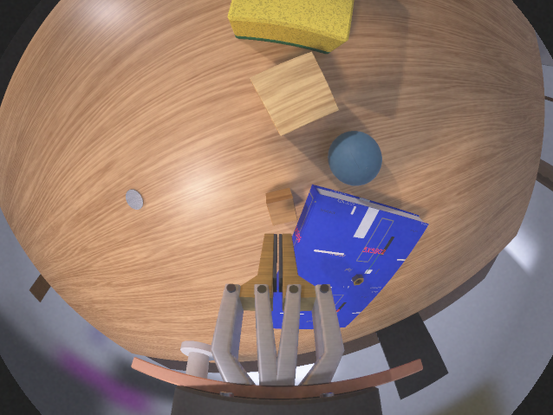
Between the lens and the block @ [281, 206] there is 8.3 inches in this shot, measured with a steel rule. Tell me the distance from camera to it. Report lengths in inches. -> 8.3 inches
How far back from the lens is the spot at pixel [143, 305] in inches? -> 13.8 inches
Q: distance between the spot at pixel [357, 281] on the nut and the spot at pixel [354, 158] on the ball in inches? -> 8.6 inches
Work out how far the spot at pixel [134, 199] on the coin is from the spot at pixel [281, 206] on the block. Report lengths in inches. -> 7.9 inches
